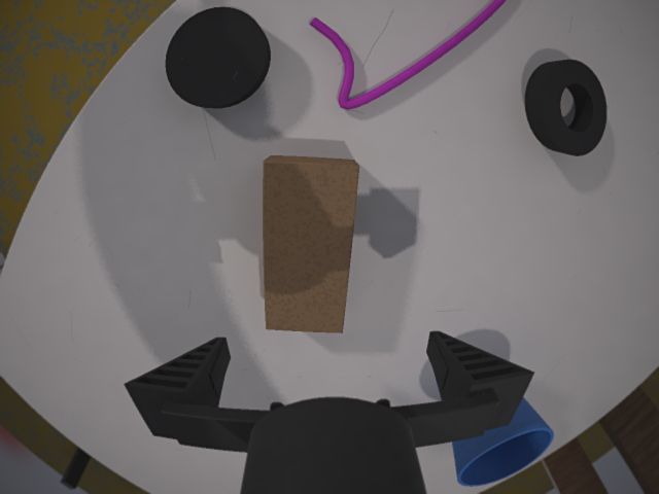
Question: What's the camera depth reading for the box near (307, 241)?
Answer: 6.6 inches

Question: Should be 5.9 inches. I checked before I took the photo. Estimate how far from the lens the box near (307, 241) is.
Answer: 5.9 inches

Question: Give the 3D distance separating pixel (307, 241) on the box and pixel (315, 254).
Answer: 0.3 inches

